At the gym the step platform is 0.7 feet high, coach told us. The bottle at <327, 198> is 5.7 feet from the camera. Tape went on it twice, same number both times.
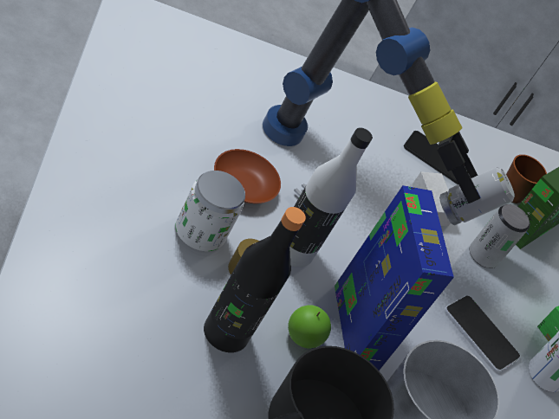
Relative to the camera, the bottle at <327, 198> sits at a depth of 5.7 feet.
